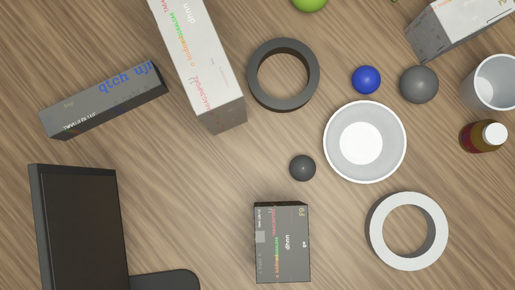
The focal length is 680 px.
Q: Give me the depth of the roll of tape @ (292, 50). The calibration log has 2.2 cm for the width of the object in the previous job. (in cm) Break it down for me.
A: Real size ≈ 10.4 cm
Edges: (252, 54), (313, 95)
Size in the image = √((313 − 252)² + (95 − 54)²) = 73 px
Depth = focal length × real size ÷ size in the image = 680 × 10.4 ÷ 73 = 96.9 cm
